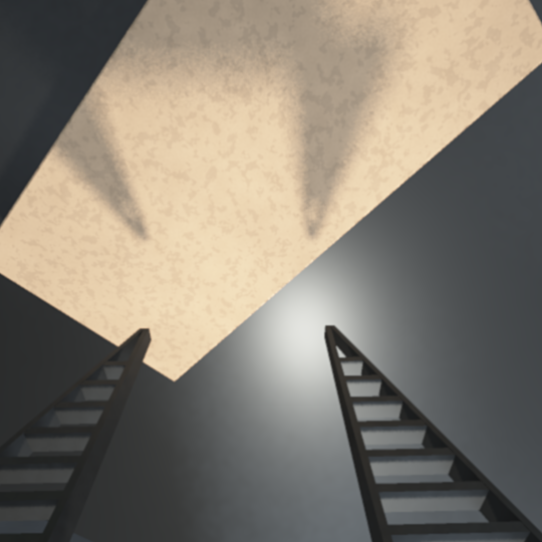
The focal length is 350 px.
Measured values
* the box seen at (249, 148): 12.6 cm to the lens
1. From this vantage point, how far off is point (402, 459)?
The depth is 8.2 cm.
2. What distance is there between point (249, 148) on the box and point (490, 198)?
I get 11.5 cm.
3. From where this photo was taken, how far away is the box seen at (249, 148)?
Based on your figure, 12.6 cm.
